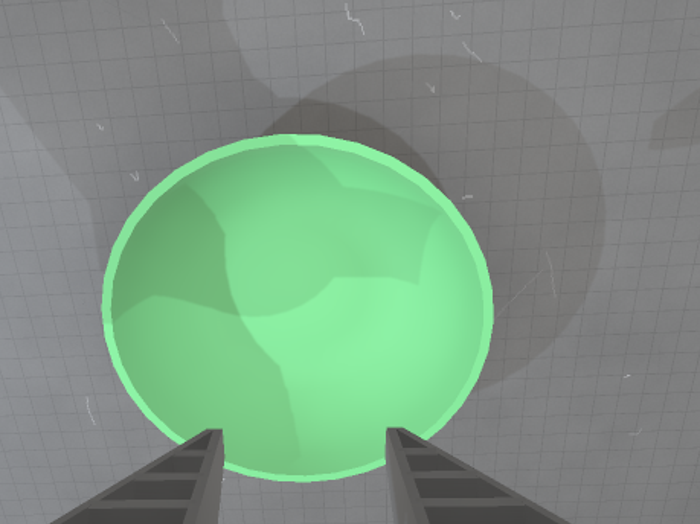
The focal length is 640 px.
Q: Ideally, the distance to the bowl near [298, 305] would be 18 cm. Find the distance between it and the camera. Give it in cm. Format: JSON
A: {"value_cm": 23.6}
